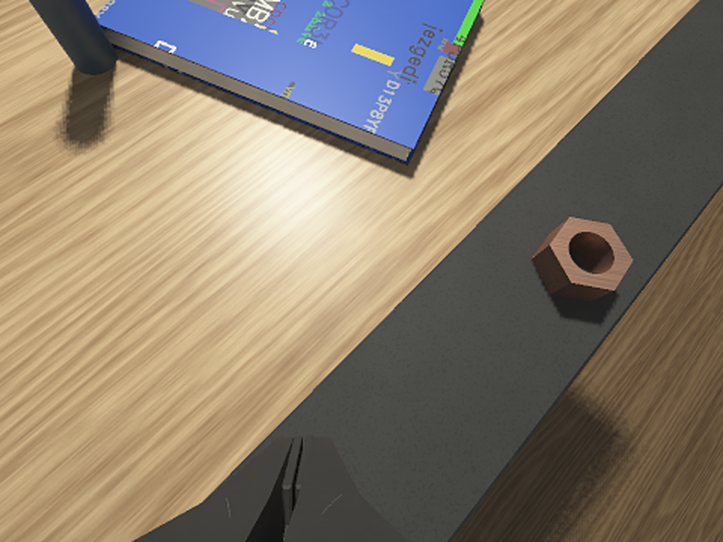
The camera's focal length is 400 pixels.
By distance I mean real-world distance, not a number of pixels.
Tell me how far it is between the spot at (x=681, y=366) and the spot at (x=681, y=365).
4mm

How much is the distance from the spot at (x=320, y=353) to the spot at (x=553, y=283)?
109mm

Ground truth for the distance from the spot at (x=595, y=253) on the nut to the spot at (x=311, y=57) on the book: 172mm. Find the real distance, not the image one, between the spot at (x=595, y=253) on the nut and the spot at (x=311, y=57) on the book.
172mm

